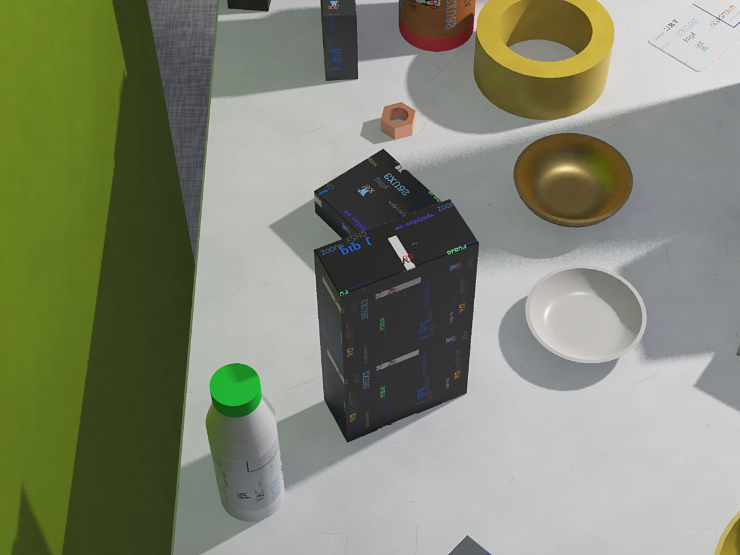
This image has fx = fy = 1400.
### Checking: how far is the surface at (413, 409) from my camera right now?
Approximately 96.4cm.

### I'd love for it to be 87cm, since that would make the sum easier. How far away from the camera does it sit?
About 96.4cm from the camera.

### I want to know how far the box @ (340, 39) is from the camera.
Its depth is about 112.9cm.

